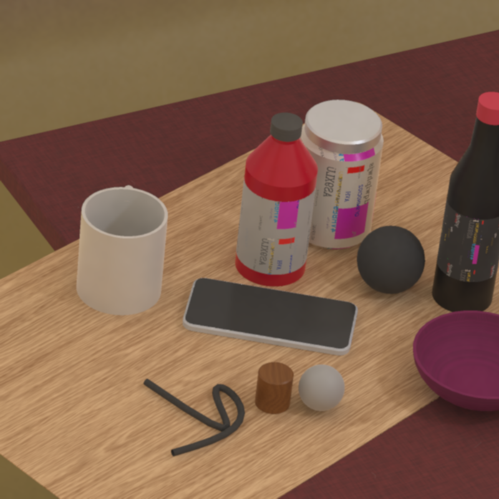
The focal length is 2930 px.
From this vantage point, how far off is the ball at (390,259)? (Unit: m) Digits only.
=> 2.82
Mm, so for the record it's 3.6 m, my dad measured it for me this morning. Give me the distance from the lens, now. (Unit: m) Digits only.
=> 3.6
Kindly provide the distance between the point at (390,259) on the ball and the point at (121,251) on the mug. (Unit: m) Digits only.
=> 0.34
